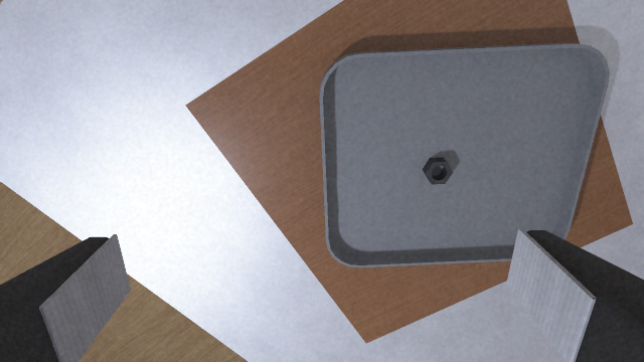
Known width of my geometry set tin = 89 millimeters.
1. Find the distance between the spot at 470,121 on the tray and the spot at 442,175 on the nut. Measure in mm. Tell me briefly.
Looks like 63 mm.
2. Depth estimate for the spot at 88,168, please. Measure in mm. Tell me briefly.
It's 397 mm away.
